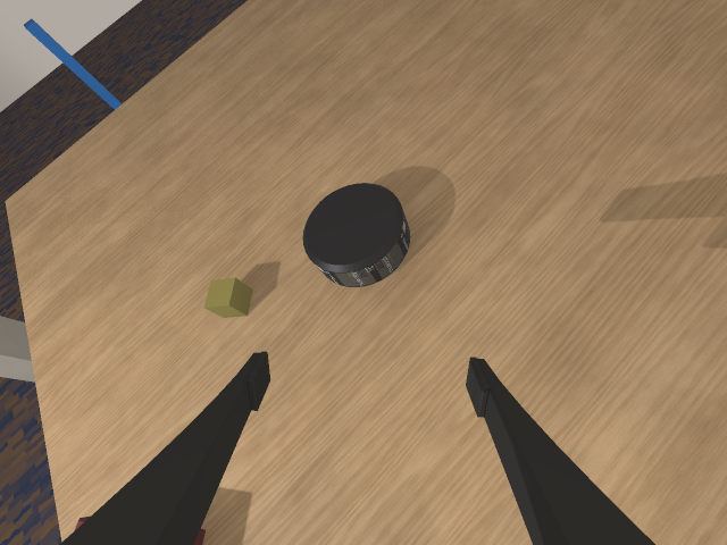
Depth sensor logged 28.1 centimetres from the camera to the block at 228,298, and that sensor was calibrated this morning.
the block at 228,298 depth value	28.1 centimetres
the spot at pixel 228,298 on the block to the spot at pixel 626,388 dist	28 centimetres
